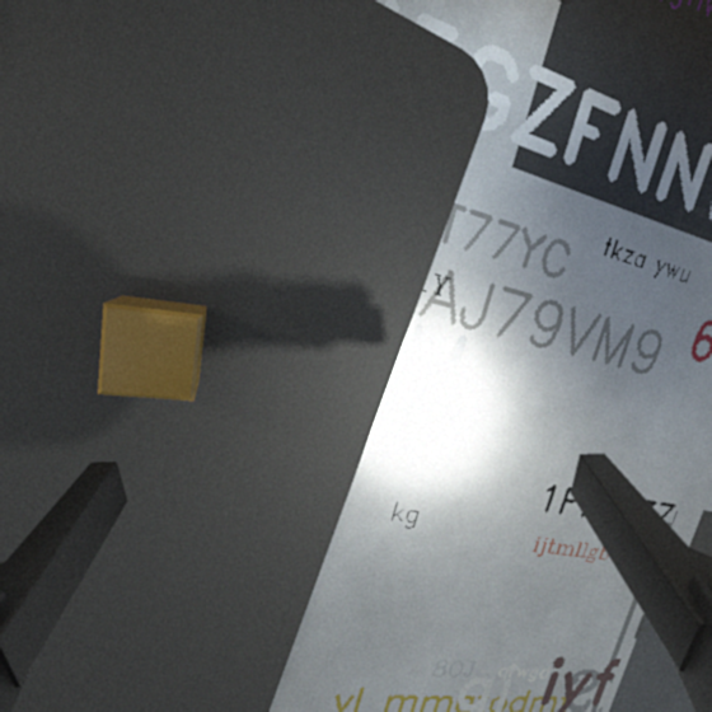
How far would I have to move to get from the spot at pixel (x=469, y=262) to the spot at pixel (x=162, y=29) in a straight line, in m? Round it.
0.12

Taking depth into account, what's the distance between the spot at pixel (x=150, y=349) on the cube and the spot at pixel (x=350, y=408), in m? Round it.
0.07

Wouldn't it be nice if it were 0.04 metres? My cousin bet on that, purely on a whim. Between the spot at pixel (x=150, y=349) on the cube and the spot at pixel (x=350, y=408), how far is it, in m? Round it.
0.07

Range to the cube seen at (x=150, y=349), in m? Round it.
0.13

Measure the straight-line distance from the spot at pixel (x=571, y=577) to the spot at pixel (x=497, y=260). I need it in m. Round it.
0.14

